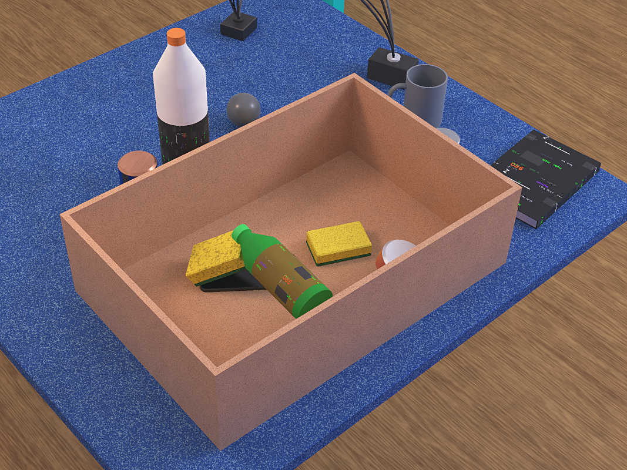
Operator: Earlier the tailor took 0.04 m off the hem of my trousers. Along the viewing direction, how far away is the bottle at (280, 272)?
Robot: 1.54 m.
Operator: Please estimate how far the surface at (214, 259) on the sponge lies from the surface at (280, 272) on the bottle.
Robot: 0.15 m.
